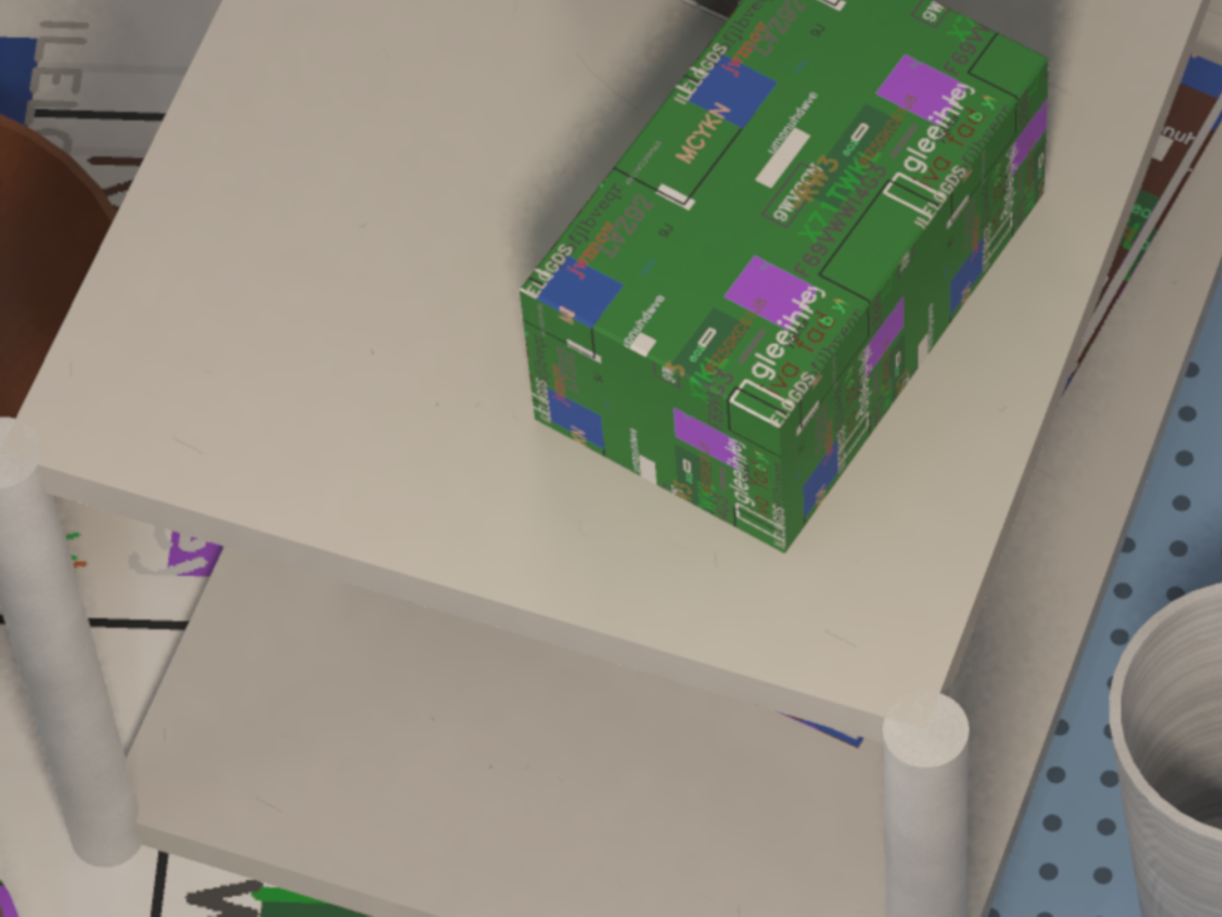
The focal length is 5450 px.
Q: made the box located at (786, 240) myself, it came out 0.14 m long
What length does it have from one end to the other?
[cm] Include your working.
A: True size = 14.0 cm (given)
No estimate is needed, so the answer is 14.0 cm.
